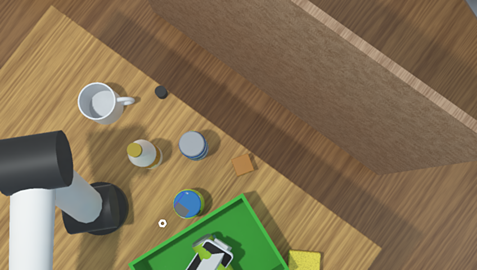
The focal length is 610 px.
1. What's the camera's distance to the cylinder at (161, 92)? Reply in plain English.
I'd estimate 1.48 m.
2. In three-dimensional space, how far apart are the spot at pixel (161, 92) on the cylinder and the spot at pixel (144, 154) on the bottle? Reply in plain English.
I'd say 0.21 m.
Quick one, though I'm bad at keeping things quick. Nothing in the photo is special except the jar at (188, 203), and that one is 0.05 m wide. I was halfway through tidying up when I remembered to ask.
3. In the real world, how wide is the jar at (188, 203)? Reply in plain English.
0.05 m
